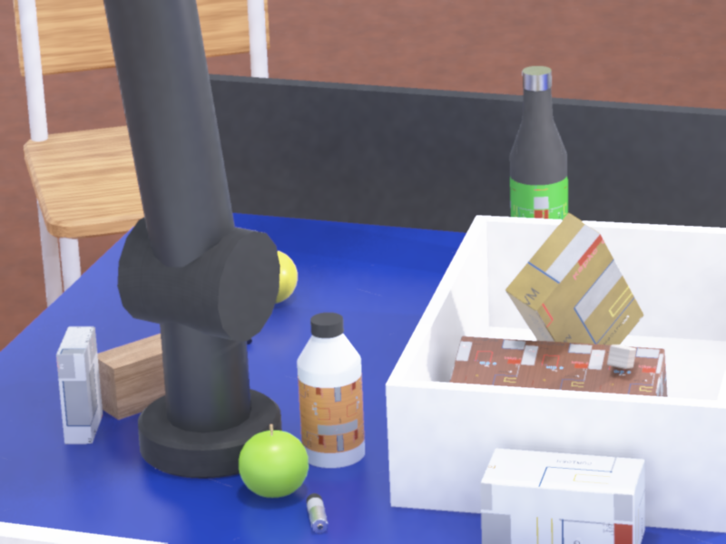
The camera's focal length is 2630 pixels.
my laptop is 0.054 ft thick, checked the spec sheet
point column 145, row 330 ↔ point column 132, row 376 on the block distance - 0.7 ft.
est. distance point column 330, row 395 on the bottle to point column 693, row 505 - 1.1 ft.
